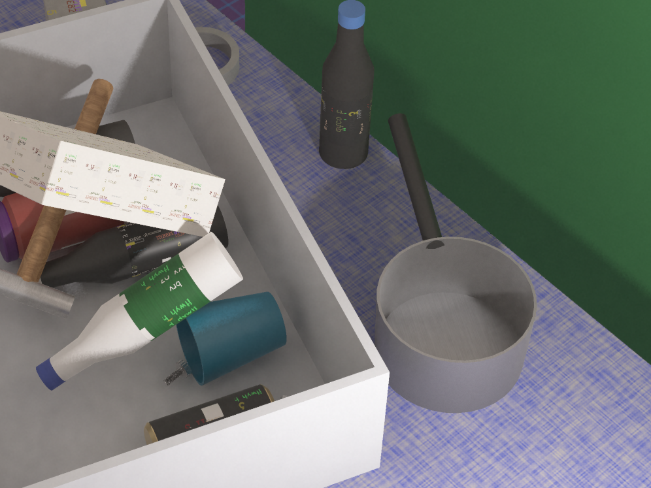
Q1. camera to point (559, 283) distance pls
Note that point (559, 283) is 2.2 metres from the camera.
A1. 2.2 metres

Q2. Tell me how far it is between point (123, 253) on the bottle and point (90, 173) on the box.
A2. 0.19 metres

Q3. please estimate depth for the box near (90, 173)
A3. 1.5 metres

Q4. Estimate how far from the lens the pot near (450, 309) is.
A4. 1.71 metres

